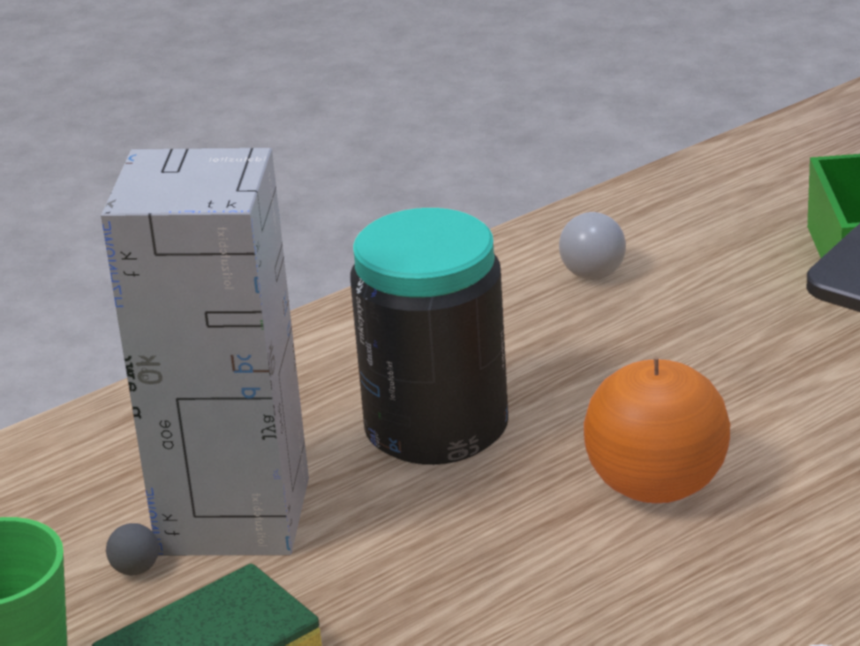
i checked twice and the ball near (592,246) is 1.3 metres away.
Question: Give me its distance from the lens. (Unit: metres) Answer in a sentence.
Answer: No need to estimate: it's 1.3 metres.

